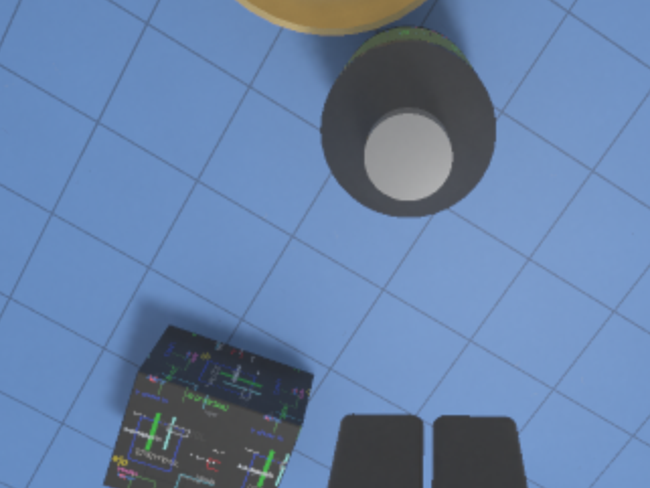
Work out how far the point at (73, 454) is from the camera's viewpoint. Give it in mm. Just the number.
507
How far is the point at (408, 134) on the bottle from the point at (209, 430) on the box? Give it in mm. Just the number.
215
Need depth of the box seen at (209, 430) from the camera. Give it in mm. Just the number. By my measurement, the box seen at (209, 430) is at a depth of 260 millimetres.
260
